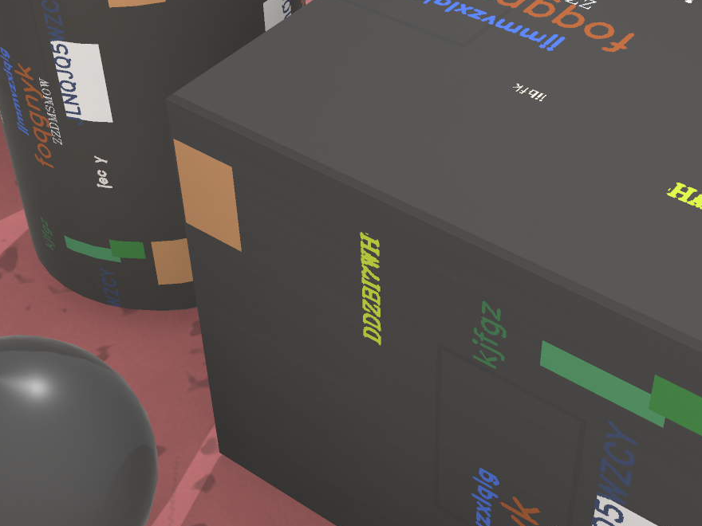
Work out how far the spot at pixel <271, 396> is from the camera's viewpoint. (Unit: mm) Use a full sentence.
The depth of the spot at pixel <271, 396> is 208 mm.
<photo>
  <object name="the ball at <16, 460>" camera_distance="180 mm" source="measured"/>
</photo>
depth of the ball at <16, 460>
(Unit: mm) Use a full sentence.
The depth of the ball at <16, 460> is 180 mm.
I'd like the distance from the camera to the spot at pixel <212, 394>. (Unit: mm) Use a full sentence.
Measured from the camera, the spot at pixel <212, 394> is 216 mm away.
